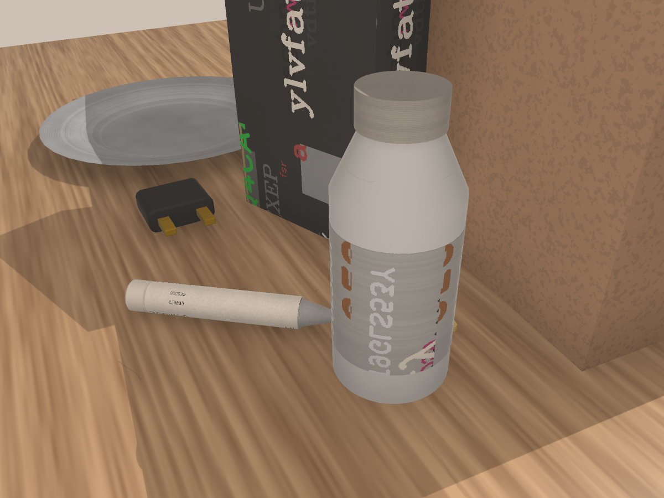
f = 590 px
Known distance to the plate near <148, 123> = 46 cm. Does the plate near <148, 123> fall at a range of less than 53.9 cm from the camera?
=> Yes.
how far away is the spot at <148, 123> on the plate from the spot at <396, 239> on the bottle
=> About 33.6 cm.
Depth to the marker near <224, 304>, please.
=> About 25.5 cm.
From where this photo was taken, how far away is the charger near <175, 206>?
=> About 32.6 cm.
